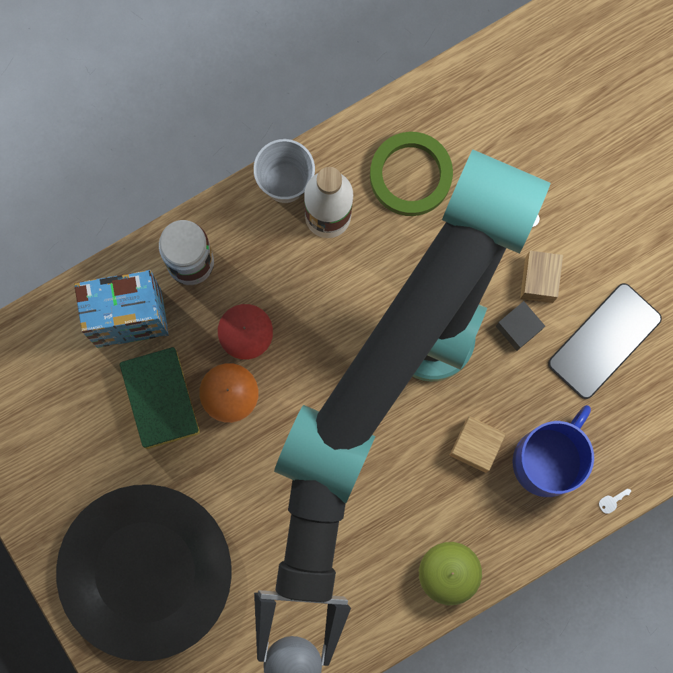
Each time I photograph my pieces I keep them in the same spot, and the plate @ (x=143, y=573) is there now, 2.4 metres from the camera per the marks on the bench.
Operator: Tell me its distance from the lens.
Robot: The stated value is 2.4 metres.
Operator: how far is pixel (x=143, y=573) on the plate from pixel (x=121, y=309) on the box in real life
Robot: I get 0.35 metres.
